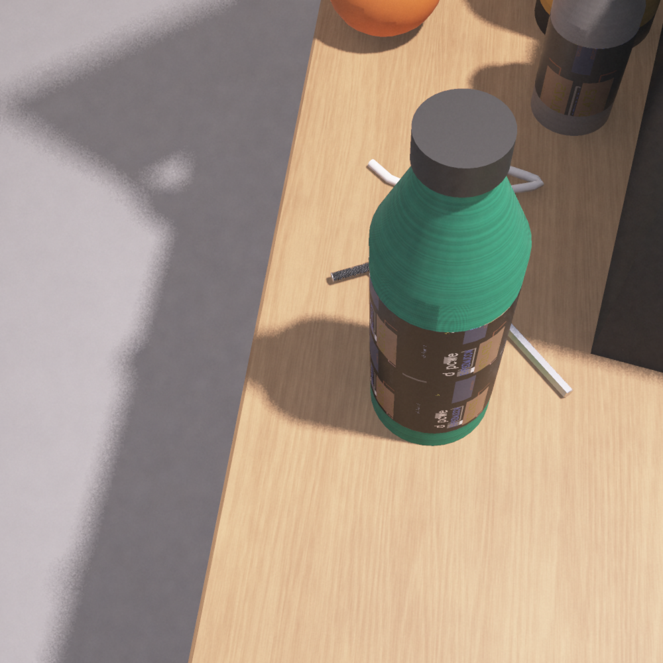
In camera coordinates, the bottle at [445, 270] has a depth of 0.271 m.
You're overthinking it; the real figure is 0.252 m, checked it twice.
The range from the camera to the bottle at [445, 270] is 0.252 m.
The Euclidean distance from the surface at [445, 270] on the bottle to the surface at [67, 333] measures 1.054 m.
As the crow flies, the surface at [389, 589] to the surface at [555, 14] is 0.261 m.
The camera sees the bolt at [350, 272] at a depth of 0.396 m.
